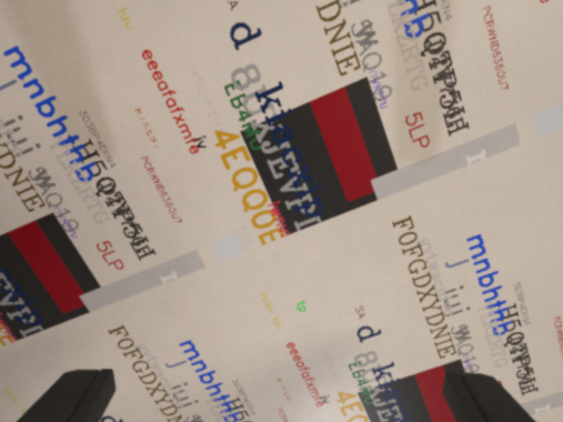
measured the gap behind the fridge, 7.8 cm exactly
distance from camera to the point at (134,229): 10.6 cm
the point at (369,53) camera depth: 9.3 cm
